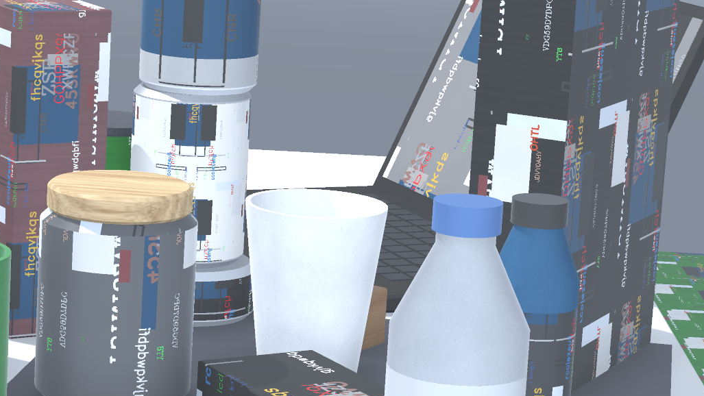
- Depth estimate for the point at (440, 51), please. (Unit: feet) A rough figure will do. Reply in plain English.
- About 6 feet from the camera.
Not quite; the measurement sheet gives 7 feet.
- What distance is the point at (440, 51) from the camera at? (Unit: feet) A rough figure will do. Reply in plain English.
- I'll go with the given 7 feet.
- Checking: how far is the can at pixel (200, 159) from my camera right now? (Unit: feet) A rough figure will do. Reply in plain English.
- The depth is 5 feet.
